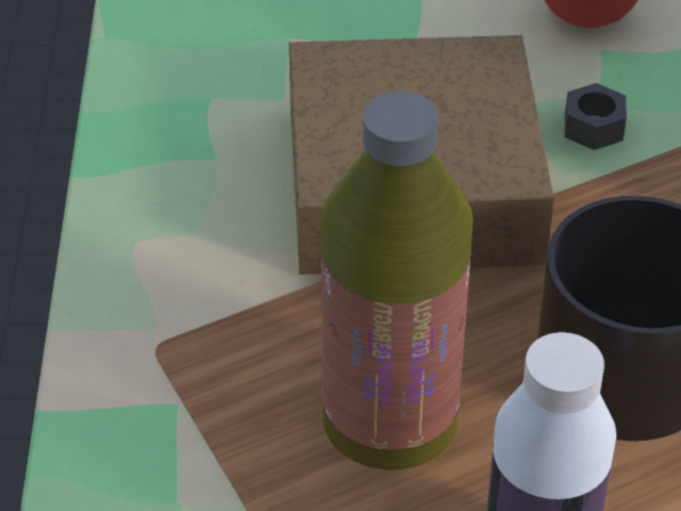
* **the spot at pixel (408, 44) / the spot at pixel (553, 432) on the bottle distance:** 33 centimeters
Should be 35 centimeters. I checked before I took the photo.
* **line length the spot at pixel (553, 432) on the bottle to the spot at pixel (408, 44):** 35 centimeters
